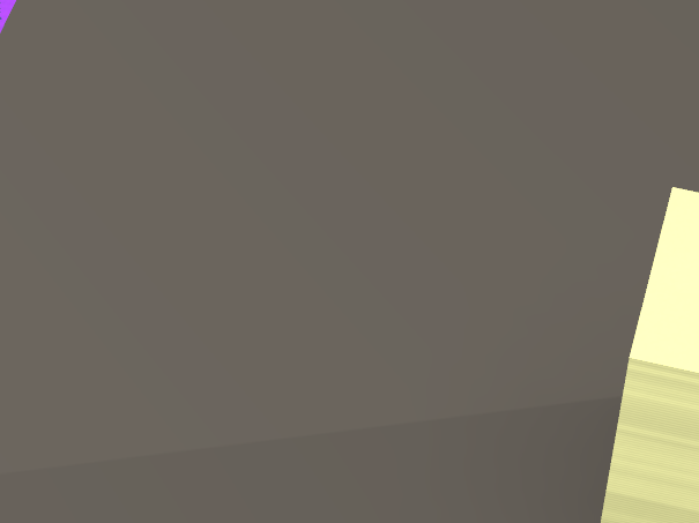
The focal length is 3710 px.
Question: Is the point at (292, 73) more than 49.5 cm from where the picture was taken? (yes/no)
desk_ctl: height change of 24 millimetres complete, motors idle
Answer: Yes.

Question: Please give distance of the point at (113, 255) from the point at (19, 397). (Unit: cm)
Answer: 3.9 cm.

